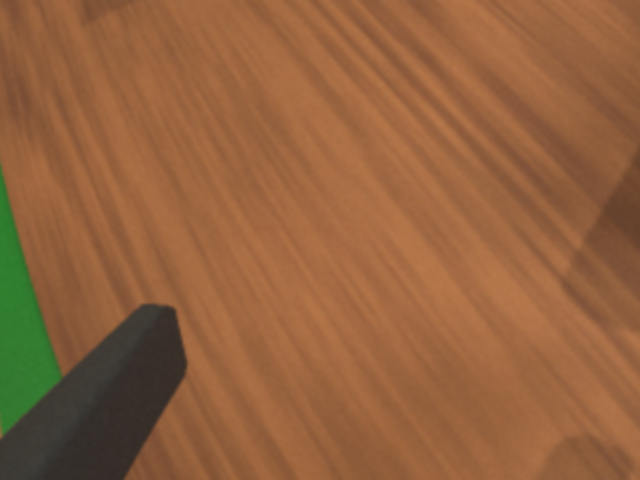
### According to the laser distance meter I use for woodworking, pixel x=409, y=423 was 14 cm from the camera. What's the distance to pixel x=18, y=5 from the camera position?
The depth is 27.2 cm.

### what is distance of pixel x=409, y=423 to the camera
No need to estimate: it's 14 cm.

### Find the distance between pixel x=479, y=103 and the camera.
The depth is 16.4 cm.

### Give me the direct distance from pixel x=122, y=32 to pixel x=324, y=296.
I get 12.7 cm.

